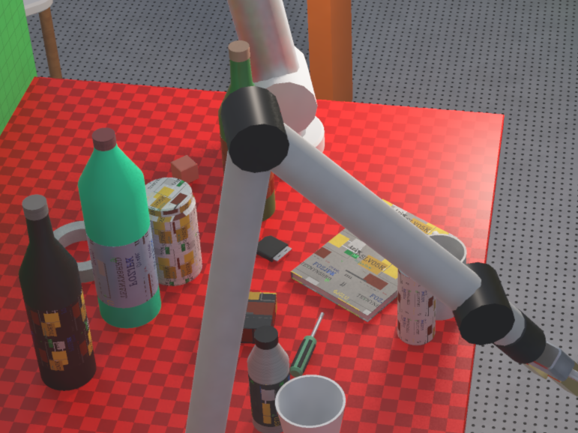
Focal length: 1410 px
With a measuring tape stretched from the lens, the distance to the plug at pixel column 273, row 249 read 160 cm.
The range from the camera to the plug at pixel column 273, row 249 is 160 cm.
